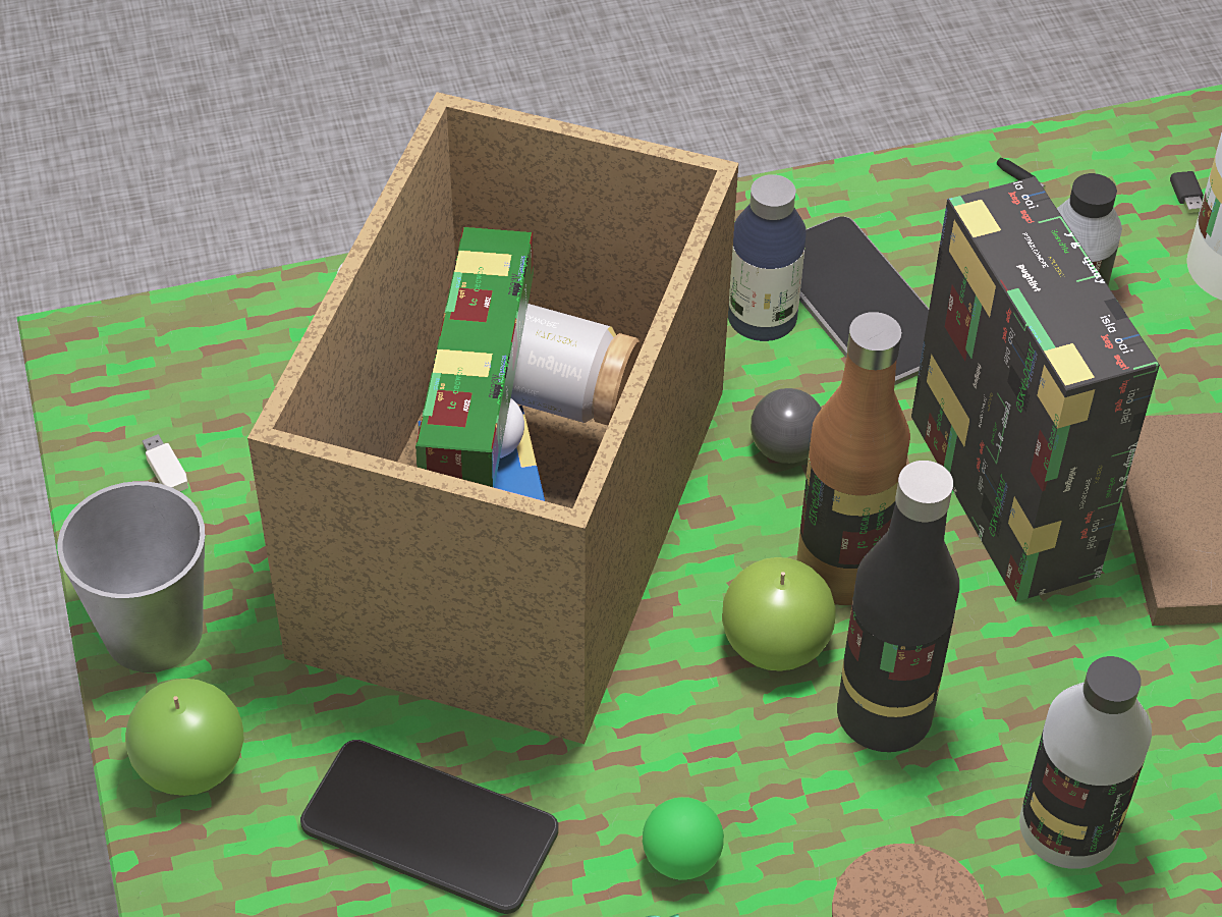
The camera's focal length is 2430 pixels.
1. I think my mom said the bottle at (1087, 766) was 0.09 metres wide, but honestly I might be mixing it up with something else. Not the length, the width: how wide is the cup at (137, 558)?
0.08 metres
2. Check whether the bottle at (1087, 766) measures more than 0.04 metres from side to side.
Yes
